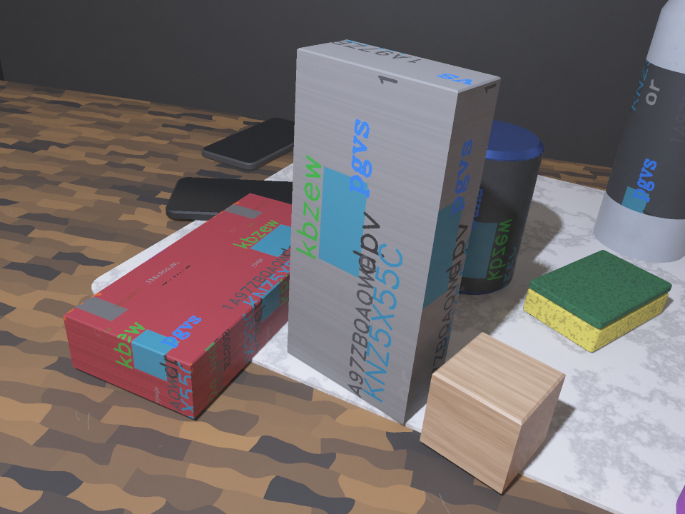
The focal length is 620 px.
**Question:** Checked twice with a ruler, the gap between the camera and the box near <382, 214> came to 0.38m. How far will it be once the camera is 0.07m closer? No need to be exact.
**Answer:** That would be 0.31m.

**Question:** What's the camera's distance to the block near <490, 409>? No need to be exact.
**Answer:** It's 0.37m away.

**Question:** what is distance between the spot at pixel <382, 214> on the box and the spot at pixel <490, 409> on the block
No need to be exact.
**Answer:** Straight line: 0.13m.

